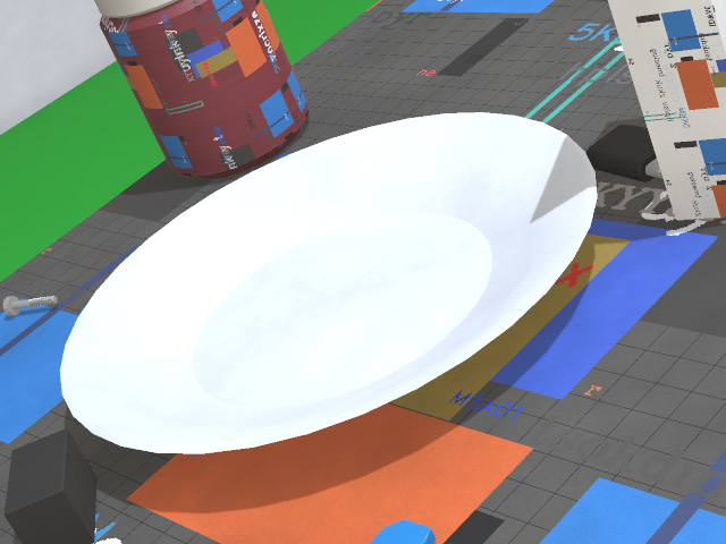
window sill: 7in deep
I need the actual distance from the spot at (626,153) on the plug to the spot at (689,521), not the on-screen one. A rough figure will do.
approximately 8in
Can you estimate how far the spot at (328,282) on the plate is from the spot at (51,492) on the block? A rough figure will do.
approximately 6in
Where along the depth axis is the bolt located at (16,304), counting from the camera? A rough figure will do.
approximately 28in
